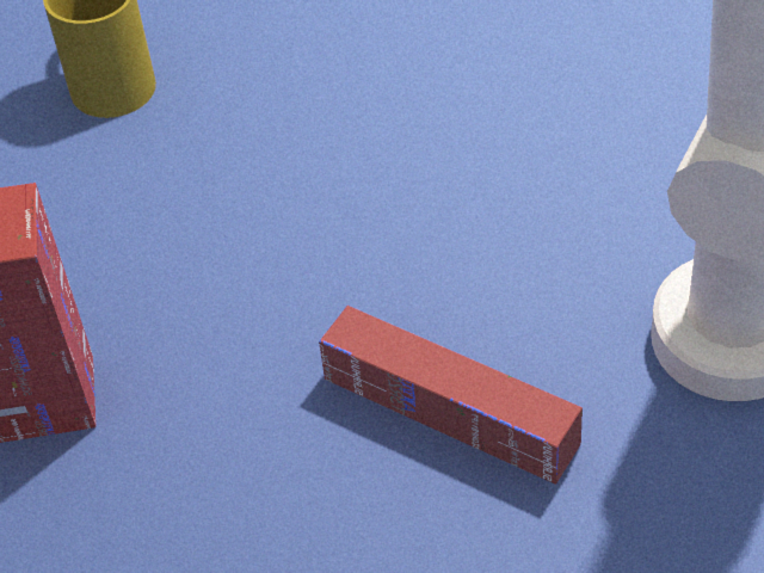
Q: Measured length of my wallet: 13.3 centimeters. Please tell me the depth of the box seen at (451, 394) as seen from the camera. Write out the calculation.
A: True size ~ 19.7 cm
Endpoints: (325, 335), (577, 449)
Size in pixels = sqrt((577 - 325)**2 + (449 - 335)**2) = 277 px
Focal length ~ 1660 px
Distance = focal length * true size / size in pixels = 1660 * 19.7 / 277 = 118.1 cm
